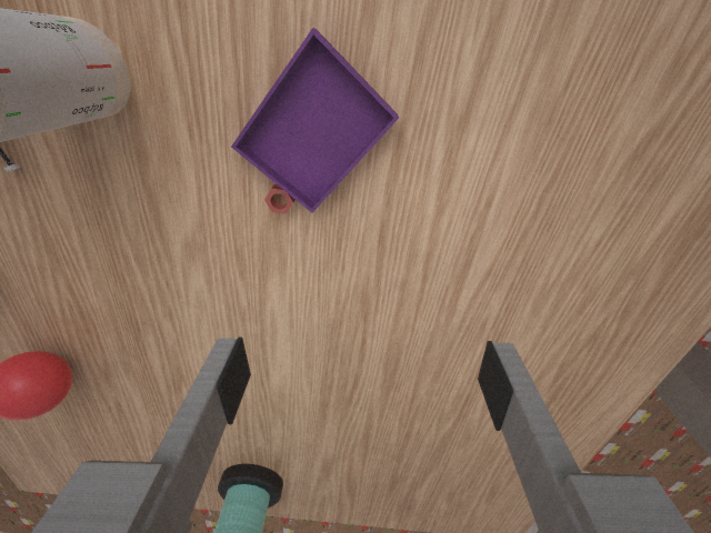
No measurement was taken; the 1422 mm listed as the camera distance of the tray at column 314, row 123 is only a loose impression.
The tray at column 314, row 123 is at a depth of 238 mm.
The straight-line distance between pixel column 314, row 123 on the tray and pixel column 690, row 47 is 237 mm.
